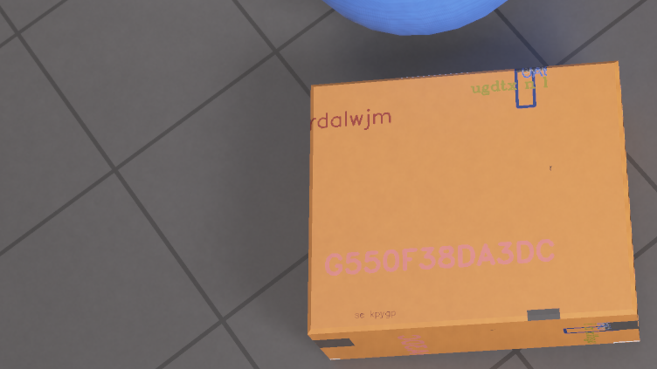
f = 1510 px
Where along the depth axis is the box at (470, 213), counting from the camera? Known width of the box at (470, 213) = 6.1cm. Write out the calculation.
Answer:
Actual span ≈ 6.1 cm (given)
Endpoints: (309, 224), (628, 201)
Apparent span = √((628 − 309)² + (224 − 201)²) = 320 px
Depth = focal length × actual span ÷ apparent span = 1510 × 6.1 ÷ 320 = 28.8 cm
